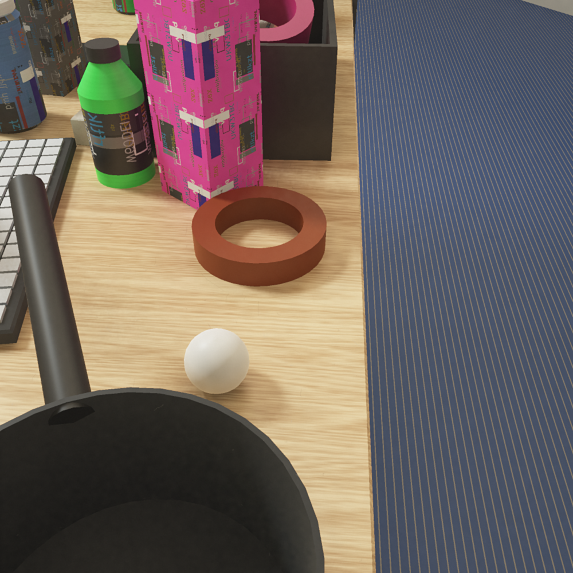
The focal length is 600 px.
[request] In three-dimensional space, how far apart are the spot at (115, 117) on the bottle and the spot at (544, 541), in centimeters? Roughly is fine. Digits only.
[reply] 110
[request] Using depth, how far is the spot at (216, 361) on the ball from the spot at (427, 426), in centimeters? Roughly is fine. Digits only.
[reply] 108
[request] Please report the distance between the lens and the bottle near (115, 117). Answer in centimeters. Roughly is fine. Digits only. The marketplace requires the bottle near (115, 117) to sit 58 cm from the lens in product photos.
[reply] 55
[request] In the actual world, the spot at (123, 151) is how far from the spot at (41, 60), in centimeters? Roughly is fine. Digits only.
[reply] 27
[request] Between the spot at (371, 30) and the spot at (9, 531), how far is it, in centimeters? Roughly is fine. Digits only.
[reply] 356
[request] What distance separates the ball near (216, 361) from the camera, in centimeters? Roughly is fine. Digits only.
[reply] 38
